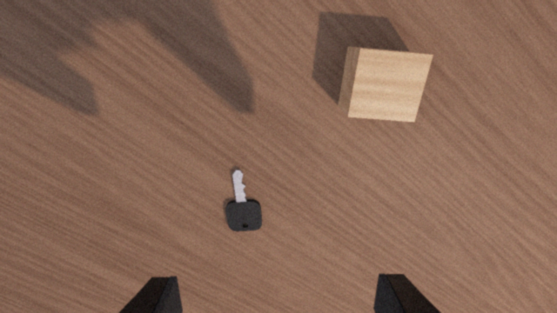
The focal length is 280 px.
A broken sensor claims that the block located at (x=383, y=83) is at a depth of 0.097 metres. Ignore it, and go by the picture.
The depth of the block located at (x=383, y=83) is 0.133 metres.
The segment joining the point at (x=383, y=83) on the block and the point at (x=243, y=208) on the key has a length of 0.111 metres.
